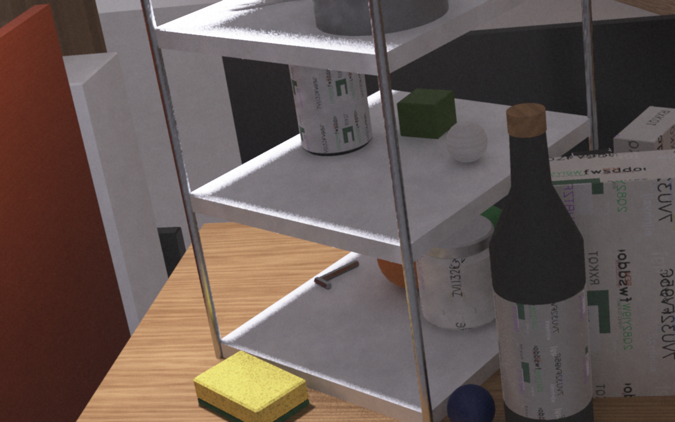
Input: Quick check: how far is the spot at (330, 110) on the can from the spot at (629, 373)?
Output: Approximately 38 centimeters.
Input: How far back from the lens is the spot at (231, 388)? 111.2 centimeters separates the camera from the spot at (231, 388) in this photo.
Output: 111.2 centimeters.
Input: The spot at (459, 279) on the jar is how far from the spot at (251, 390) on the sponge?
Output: Approximately 22.7 centimeters.
